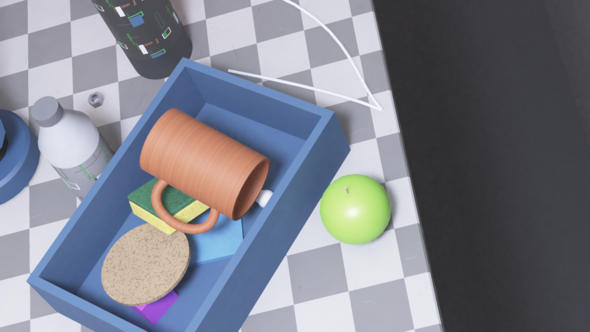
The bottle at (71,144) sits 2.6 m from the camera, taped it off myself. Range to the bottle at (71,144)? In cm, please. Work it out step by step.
Distance = 260.0 cm (your figure)
Answer: 260.0 cm
